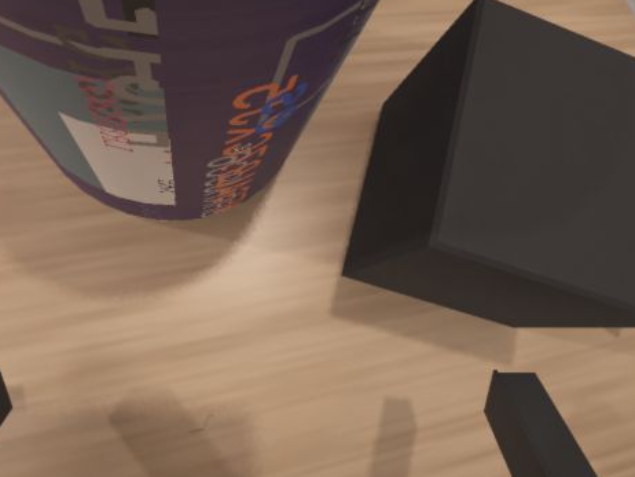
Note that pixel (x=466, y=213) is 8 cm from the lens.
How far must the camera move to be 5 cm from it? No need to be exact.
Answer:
That comes to 3 cm.
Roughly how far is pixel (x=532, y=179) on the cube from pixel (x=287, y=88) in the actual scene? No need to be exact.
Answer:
A string stretched from pixel (x=532, y=179) on the cube to pixel (x=287, y=88) would measure 5 cm.
